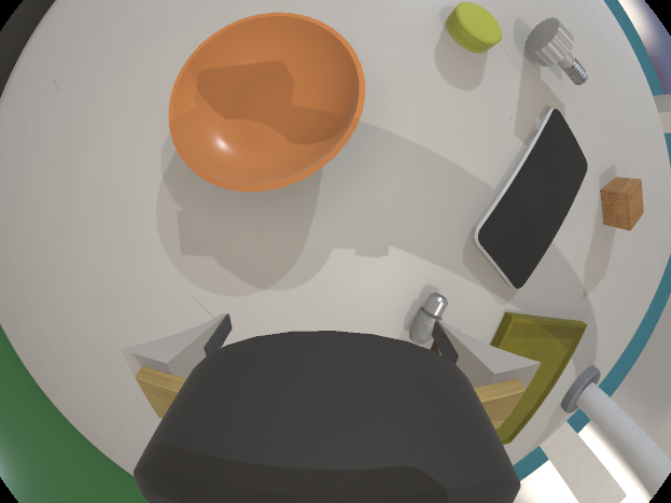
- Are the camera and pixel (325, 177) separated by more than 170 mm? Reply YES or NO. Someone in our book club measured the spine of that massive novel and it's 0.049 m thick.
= NO
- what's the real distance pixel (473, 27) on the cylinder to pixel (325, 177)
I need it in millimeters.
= 154
